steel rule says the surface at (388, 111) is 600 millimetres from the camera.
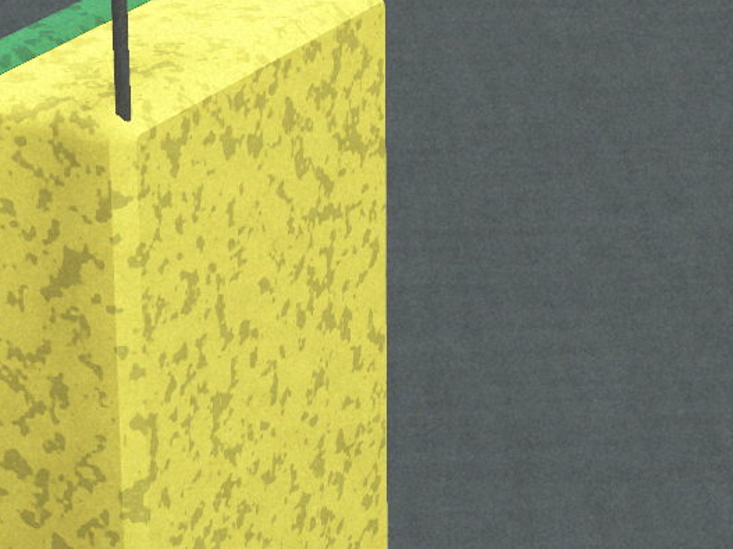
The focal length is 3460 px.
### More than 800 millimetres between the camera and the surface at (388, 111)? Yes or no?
no

